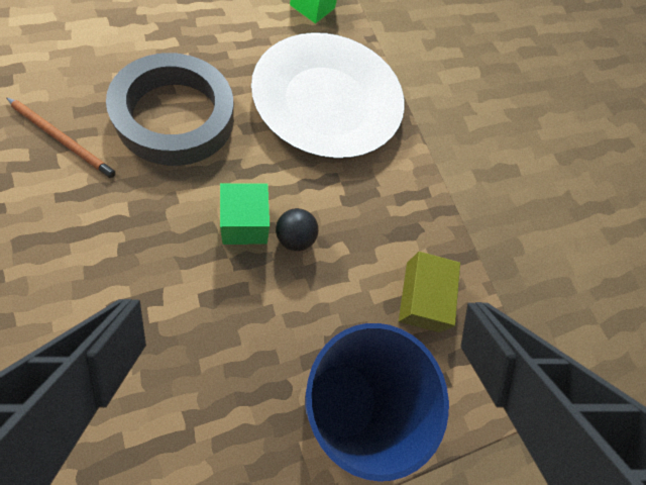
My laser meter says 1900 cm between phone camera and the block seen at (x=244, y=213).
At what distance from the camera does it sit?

That 1900 cm doesn't fit this picture. I'd estimate 32.6 cm.

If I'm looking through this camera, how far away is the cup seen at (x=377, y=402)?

31.8 cm.

